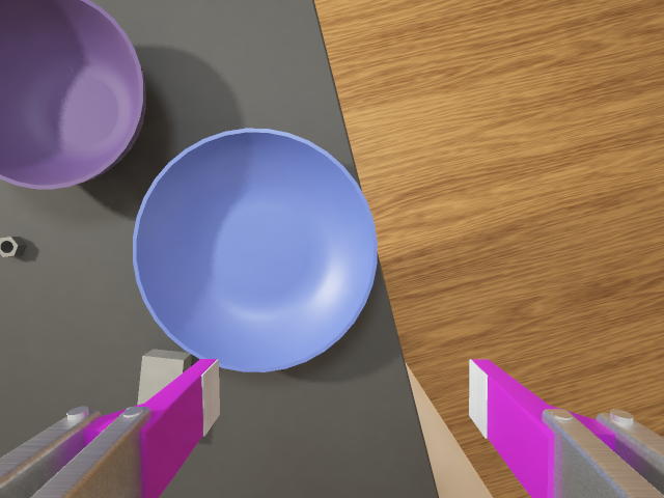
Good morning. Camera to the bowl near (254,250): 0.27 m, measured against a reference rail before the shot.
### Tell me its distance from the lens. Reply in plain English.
I'll go with the given 0.27 m.

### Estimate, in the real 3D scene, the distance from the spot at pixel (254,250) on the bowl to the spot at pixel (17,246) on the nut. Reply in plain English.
It comes to 0.19 m.

